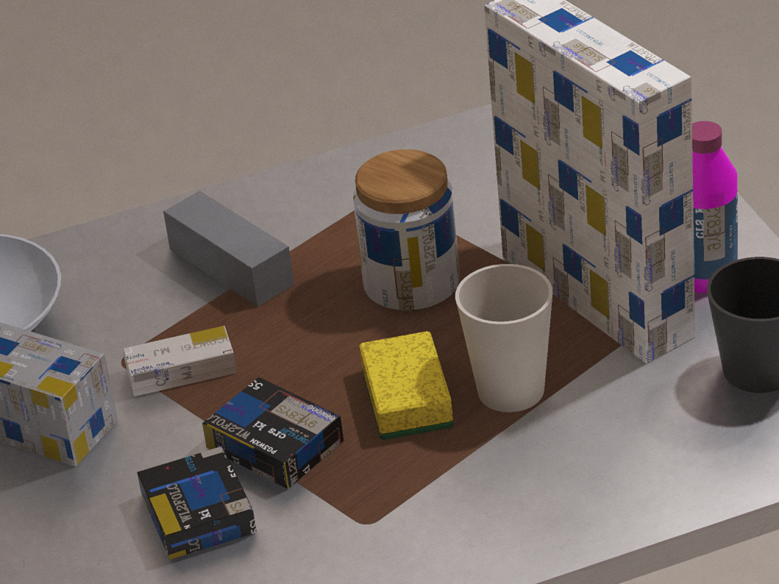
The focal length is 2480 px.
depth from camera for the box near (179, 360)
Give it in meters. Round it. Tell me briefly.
Close to 2.1 m.
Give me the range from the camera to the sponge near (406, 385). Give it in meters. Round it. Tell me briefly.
Close to 2.1 m.
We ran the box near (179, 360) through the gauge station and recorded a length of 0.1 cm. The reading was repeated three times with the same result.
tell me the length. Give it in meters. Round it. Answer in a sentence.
It looks closer to 0.1 m, so I'd double-check that 0.1 cm.
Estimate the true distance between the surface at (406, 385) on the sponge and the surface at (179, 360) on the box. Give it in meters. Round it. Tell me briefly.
Just about 0.2 m.
